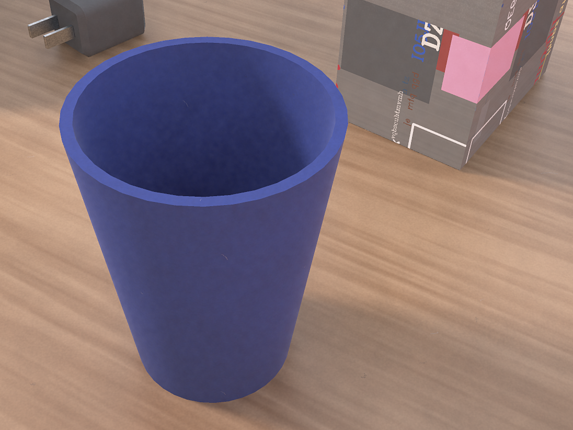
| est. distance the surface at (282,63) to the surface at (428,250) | 10 centimeters |
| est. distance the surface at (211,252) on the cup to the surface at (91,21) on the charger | 21 centimeters |
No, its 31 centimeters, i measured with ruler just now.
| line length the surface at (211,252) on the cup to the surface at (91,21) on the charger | 31 centimeters |
